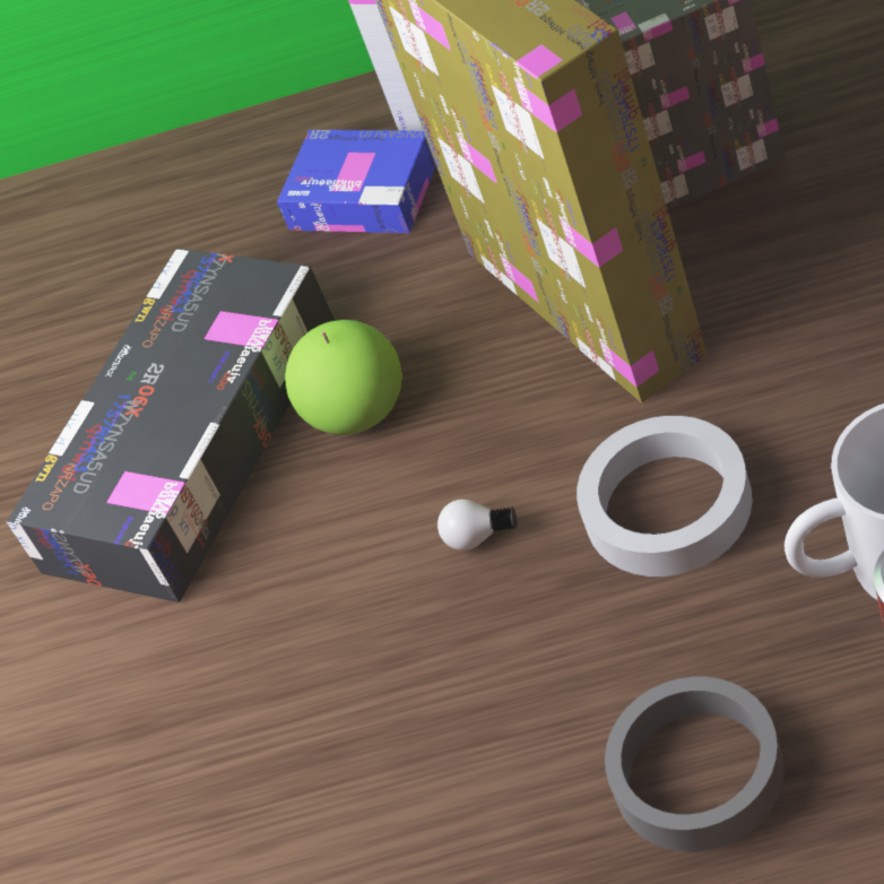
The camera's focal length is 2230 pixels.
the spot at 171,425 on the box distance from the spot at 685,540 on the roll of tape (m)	0.34
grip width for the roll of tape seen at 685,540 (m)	0.1
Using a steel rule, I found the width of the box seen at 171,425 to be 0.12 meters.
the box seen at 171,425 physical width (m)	0.12
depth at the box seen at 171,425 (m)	1.42
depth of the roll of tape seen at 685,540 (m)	1.3
